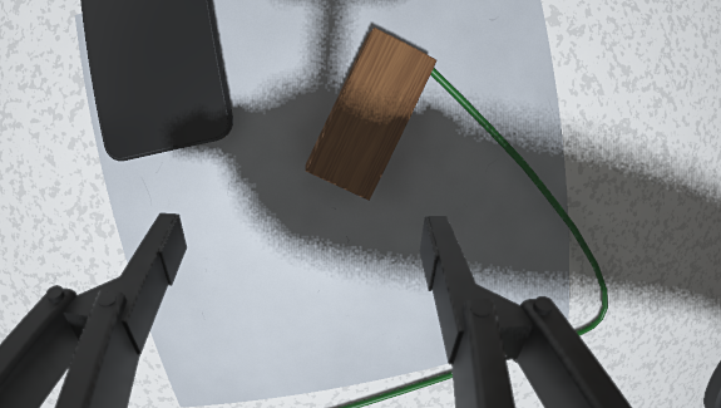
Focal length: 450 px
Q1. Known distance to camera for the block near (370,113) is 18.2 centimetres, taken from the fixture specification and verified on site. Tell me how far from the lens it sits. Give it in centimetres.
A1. 18.2 centimetres

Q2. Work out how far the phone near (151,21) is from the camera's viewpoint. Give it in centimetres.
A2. 17.4 centimetres

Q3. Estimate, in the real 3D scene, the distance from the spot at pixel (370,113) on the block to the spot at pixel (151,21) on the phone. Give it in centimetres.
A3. 10.8 centimetres

